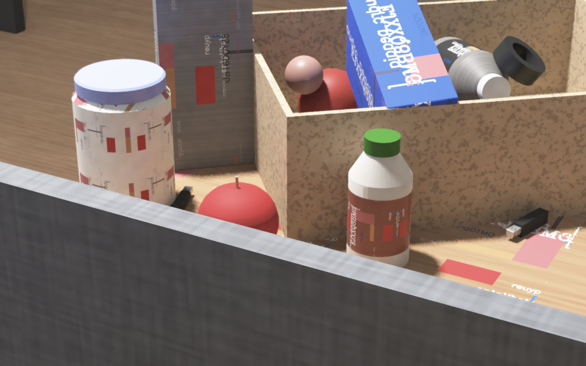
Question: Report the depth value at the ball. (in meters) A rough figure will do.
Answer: 1.09 m

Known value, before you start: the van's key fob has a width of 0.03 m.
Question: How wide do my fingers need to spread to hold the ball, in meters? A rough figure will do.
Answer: 0.04 m

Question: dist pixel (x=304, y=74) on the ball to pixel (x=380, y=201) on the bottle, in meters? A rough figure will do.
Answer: 0.25 m

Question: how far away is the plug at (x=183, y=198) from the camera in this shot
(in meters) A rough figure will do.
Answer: 1.01 m

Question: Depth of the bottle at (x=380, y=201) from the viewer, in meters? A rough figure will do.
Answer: 0.88 m

